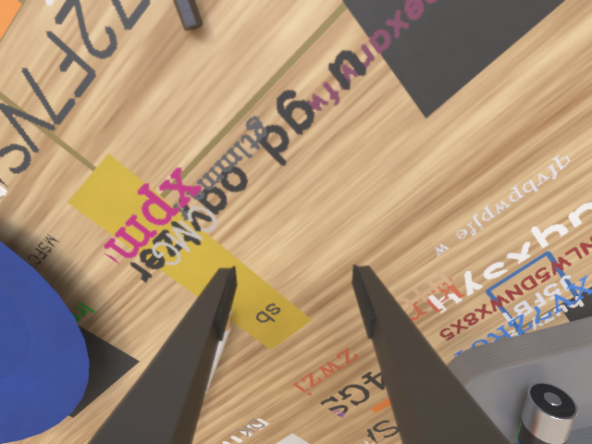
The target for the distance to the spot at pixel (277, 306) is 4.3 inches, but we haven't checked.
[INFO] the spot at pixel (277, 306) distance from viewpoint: 7.2 inches
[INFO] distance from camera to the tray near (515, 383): 8.6 inches
